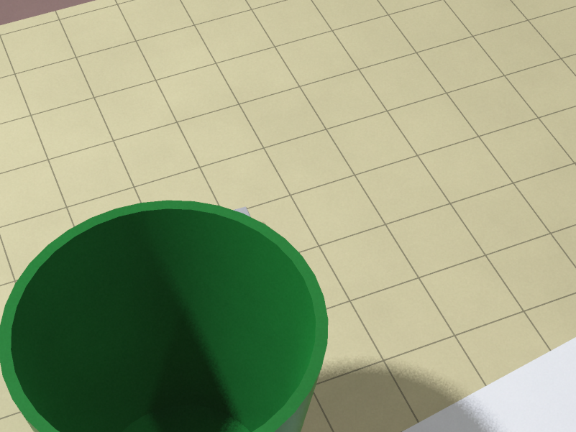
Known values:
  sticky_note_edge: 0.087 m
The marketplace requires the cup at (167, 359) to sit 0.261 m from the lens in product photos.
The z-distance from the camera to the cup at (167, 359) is 0.34 m.
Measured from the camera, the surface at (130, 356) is 0.334 m away.
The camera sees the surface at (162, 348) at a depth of 0.337 m.
